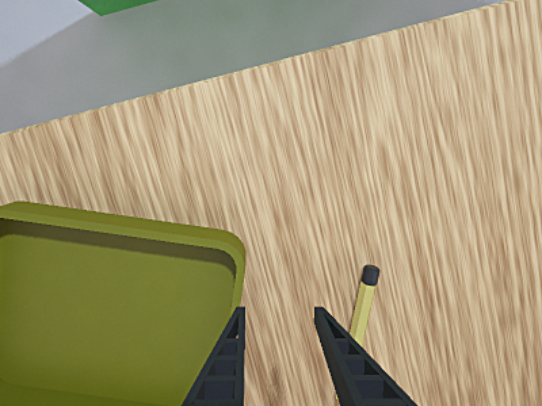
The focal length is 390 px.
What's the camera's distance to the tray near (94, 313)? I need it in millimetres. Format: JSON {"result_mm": 223}
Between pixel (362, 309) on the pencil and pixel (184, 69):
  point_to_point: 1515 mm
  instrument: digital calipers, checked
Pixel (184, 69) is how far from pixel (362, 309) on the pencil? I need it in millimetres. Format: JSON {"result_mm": 1515}
